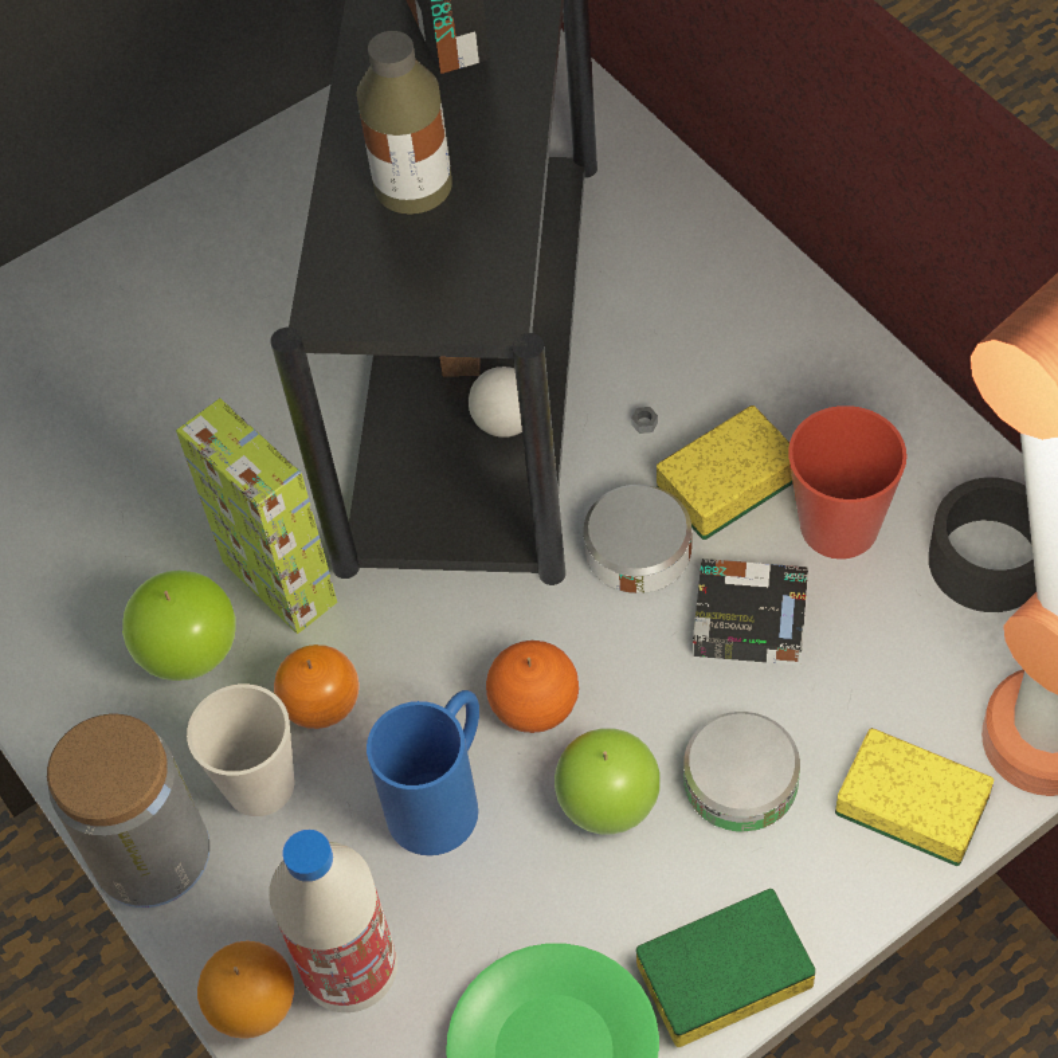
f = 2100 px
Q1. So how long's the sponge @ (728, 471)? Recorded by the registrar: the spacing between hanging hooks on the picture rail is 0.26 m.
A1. 0.1 m.

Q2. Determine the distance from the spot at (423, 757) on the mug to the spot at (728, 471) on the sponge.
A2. 0.34 m.

